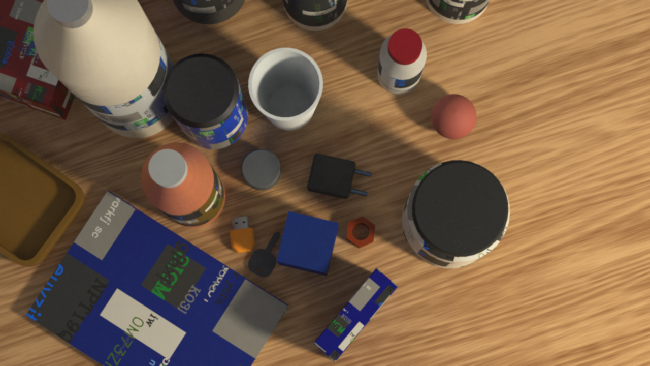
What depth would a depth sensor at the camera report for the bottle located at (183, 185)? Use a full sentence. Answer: The bottle located at (183, 185) sits 100.4cm from the camera.
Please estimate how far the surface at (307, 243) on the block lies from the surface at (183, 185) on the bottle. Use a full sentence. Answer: The surface at (307, 243) on the block and the surface at (183, 185) on the bottle are 15.8cm apart.
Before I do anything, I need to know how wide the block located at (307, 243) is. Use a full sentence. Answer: For the block located at (307, 243), the width is 4.8cm.
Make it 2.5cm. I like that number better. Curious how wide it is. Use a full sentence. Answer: In reality, the block located at (307, 243) is 4.8cm wide.
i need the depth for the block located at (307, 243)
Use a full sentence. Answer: Relative to the camera, the block located at (307, 243) sits at a depth of 111.3cm.
